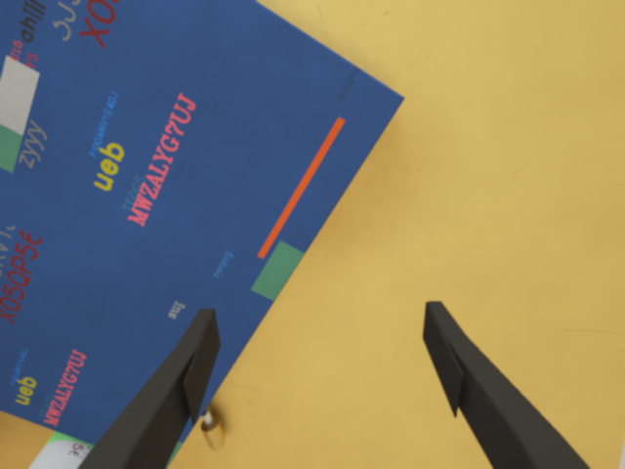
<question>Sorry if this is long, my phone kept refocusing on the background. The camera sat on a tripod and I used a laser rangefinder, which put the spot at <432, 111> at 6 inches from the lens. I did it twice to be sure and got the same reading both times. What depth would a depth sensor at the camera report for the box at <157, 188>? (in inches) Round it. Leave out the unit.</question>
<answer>6</answer>
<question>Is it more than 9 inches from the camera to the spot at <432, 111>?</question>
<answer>No</answer>
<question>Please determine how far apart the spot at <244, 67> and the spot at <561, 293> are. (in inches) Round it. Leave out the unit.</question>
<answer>7</answer>
